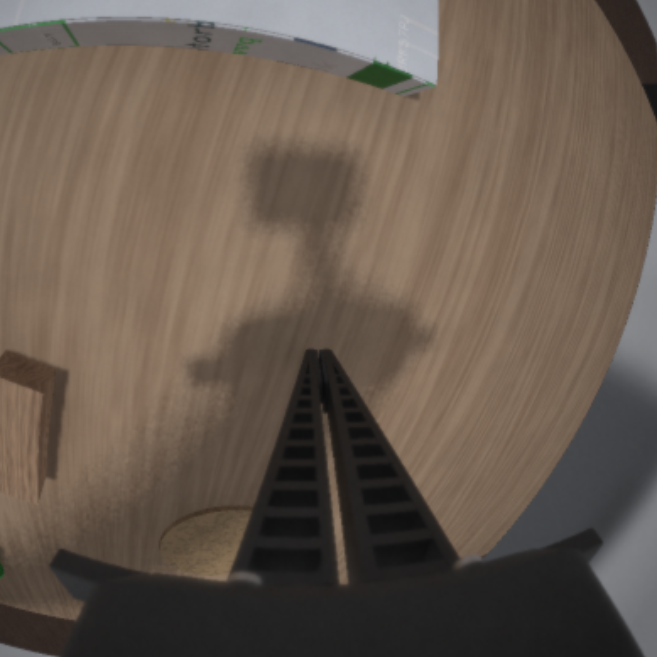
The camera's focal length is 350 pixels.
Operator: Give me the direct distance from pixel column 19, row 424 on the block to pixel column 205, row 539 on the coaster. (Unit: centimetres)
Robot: 14 cm
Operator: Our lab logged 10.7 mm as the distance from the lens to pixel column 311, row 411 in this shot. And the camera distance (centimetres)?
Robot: Roughly 10.7 cm. The 10.7 mm figure must have the wrong number or unit.
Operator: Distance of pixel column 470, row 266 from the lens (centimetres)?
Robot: 19.2 cm
